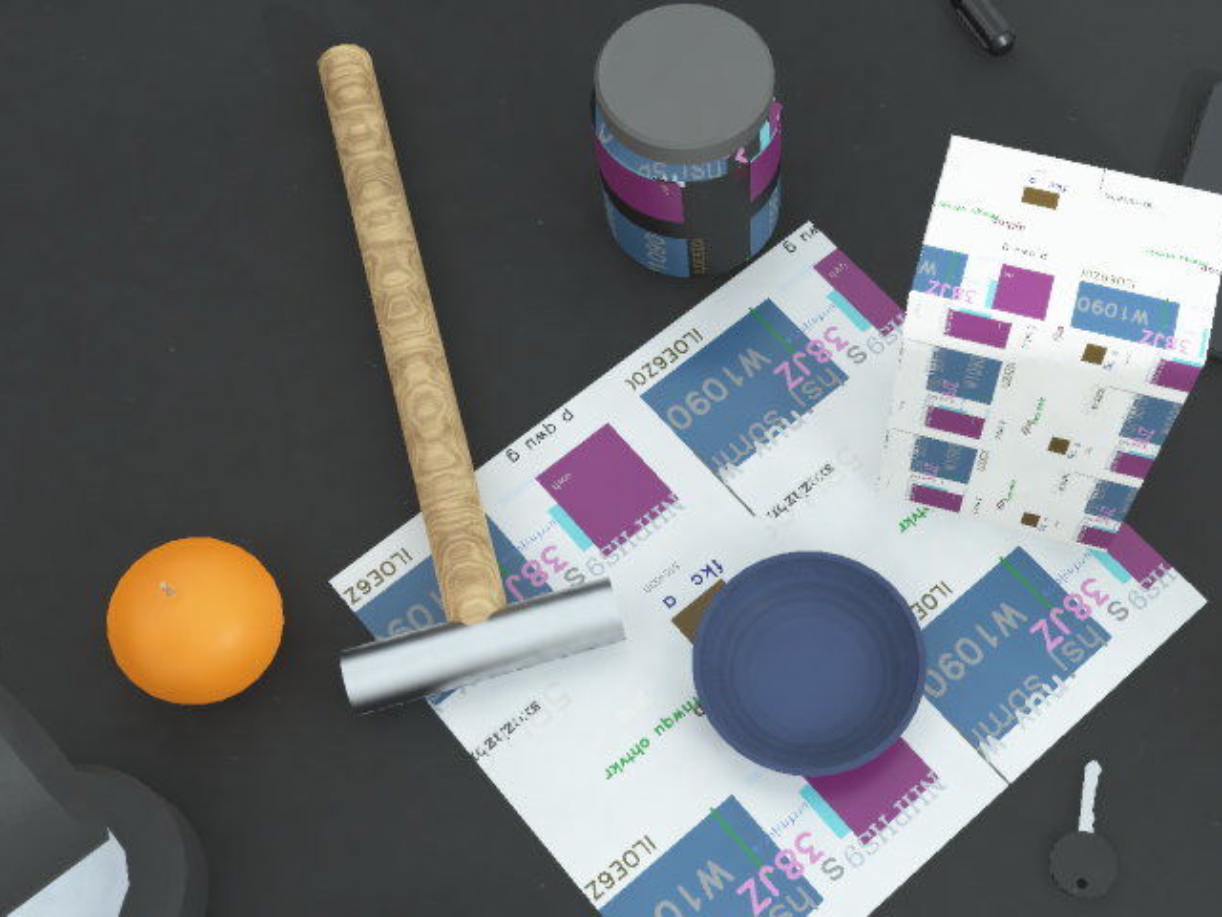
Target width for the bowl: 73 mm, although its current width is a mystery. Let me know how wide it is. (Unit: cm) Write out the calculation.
Distance from the camera ≈ 65.3 cm
Edge pixels: (692, 662), (925, 662)
Apparent size = 925 - 692 = 233 px
Focal length ≈ 1640 px
Physical size = distance from the camera × apparent size / focal length = 65.3 × 233 / 1640 = 9.3 cm
